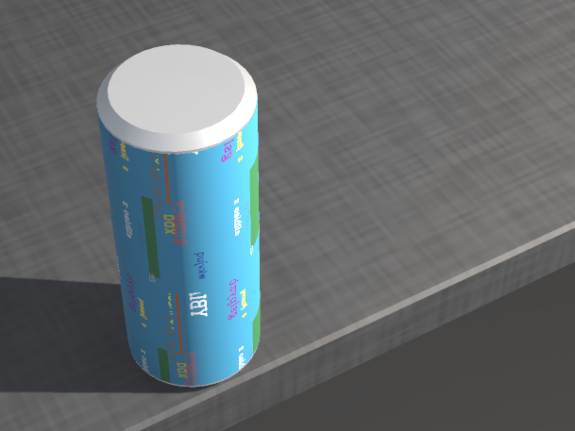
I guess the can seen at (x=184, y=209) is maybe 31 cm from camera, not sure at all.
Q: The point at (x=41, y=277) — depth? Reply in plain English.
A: The distance from the camera to the point at (x=41, y=277) is 52.6 cm.
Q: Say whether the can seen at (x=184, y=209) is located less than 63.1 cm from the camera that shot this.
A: yes
